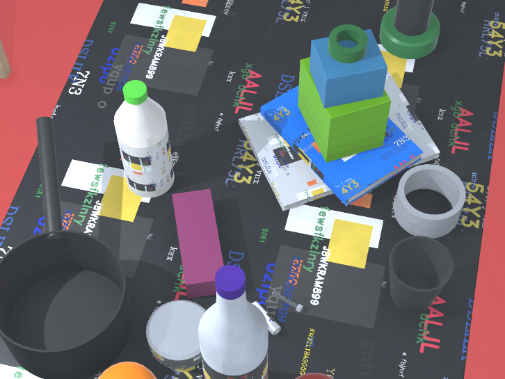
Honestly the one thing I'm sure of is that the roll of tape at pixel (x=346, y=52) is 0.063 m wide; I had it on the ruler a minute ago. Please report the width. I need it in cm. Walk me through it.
Real size = 6.3 cm (as stated)
No estimate is needed, so the answer is 6.3 cm.
